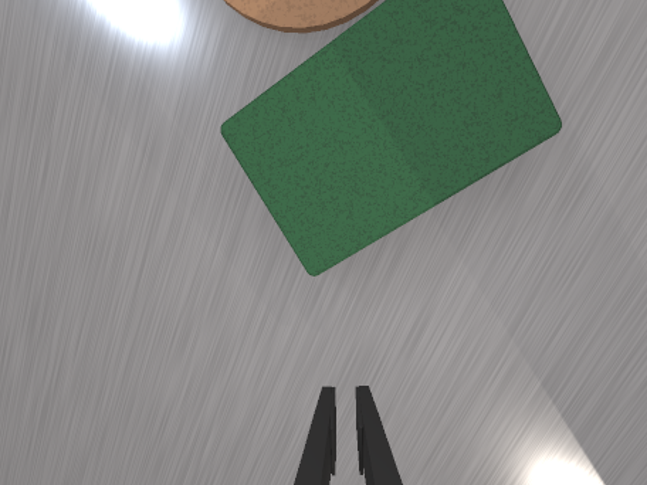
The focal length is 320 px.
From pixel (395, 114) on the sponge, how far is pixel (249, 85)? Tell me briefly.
Estimated: 7.1 centimetres.
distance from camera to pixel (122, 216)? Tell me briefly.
Approximately 16.9 centimetres.
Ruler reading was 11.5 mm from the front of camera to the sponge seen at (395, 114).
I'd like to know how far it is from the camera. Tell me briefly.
About 11.5 centimetres, going by the photo. Is 11.5 mm a typo?
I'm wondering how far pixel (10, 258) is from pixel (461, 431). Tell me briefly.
It's about 25.2 centimetres.
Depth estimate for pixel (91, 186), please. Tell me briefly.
That's 17.1 centimetres.
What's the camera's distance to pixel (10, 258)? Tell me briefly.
Roughly 18.3 centimetres.
